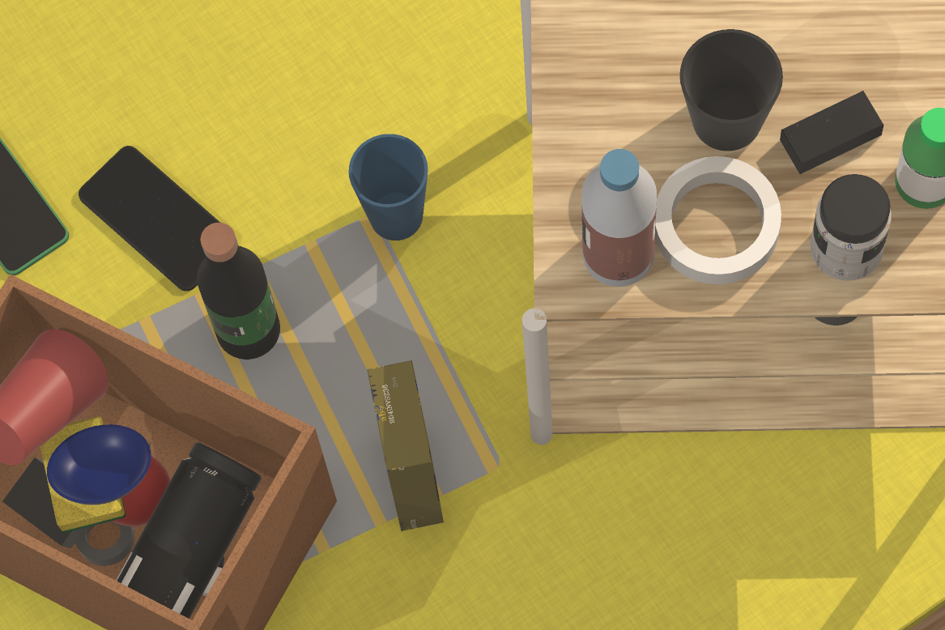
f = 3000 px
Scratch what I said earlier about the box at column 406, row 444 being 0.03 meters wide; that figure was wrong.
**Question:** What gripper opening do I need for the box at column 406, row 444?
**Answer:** 0.04 meters

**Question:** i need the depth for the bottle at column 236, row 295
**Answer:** 2.63 meters

